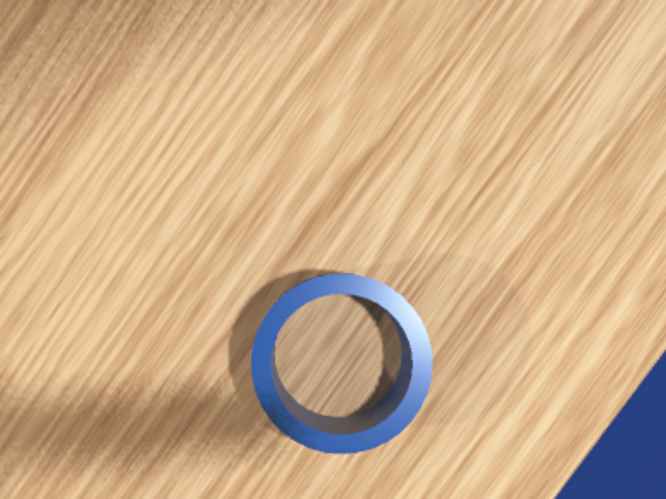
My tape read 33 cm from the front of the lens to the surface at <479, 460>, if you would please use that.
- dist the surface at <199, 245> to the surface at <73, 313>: 6 cm
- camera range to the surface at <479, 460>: 33 cm
